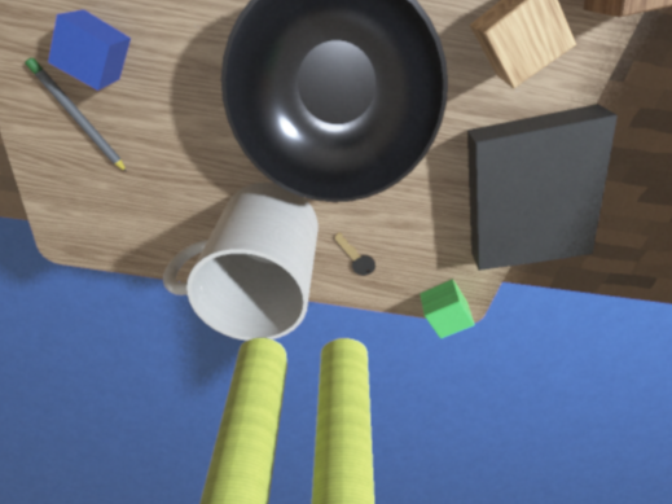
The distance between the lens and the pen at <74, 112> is 33.4 cm.
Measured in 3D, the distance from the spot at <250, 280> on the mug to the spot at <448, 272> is 19.7 cm.
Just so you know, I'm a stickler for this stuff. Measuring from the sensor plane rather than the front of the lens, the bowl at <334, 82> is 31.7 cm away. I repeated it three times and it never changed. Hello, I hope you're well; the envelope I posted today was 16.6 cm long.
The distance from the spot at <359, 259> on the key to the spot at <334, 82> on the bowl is 16.5 cm.
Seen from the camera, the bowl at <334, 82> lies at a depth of 31.7 cm.
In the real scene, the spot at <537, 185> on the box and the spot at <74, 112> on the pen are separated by 37.2 cm, point to point.
